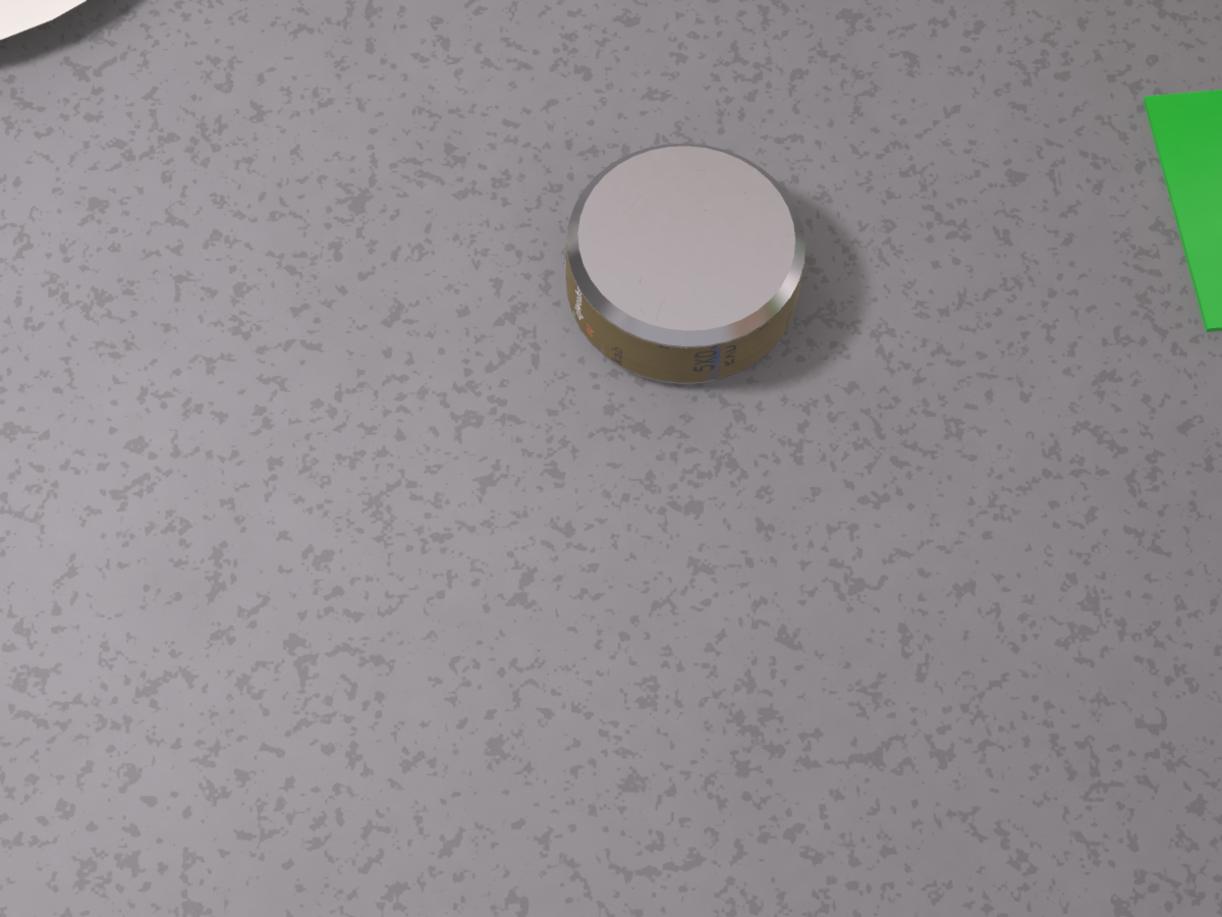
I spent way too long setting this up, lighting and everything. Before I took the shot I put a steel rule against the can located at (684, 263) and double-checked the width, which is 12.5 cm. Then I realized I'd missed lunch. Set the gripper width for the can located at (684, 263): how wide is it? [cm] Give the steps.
Actual size ≈ 12.5 cm (as stated)
There's nothing to calculate: the width is 12.5 cm.
